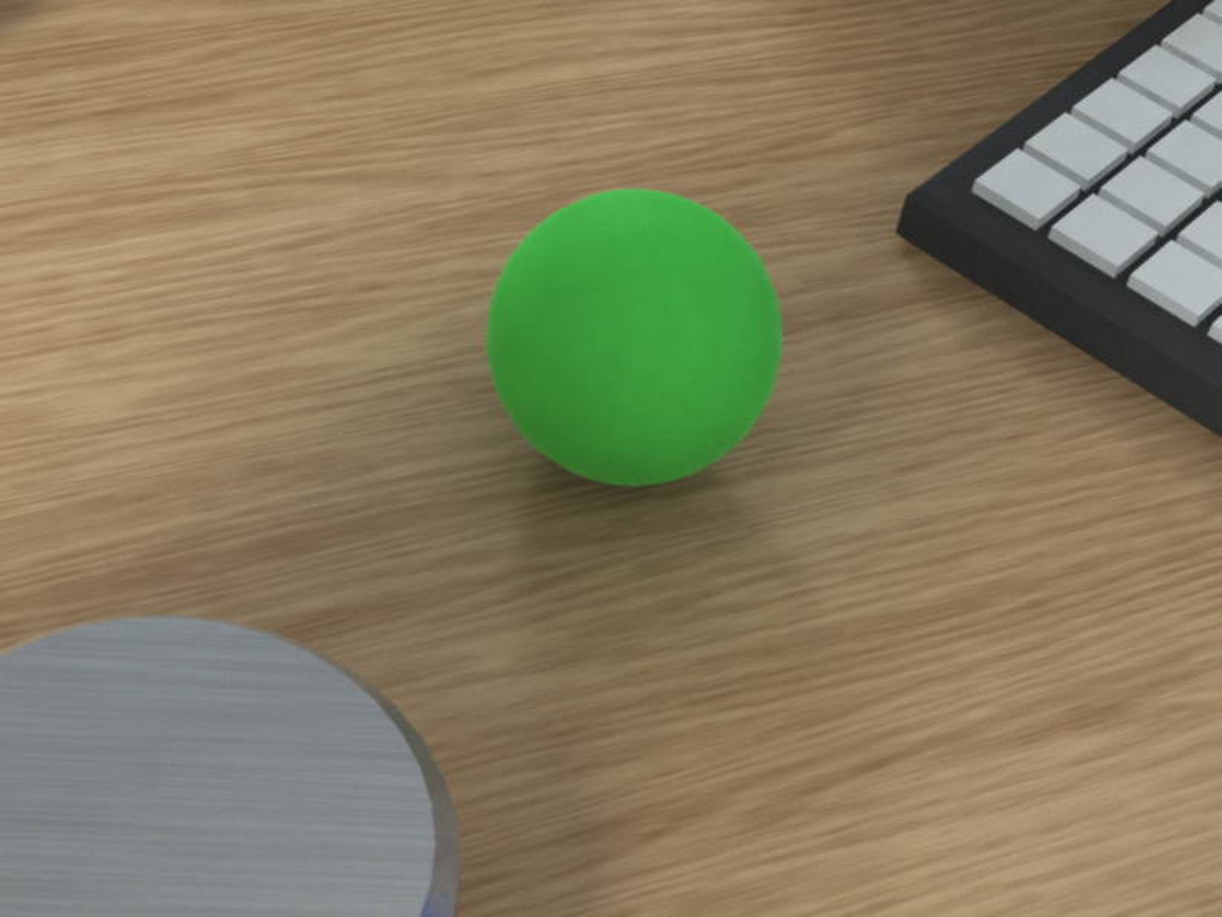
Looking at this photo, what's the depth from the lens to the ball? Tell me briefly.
I'd say 39.9 cm.
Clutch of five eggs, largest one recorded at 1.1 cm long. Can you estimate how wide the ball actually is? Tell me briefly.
Around 5.1 cm across.
